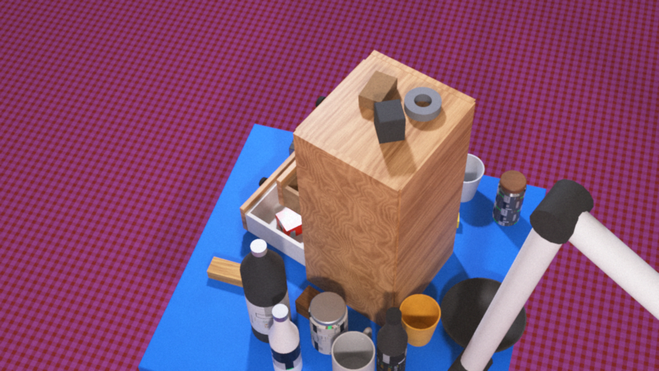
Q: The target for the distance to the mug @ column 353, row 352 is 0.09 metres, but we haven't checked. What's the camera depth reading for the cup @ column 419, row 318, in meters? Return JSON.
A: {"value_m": 1.89}
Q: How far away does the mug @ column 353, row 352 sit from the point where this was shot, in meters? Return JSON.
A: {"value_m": 1.84}
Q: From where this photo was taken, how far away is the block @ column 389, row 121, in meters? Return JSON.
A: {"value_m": 1.51}
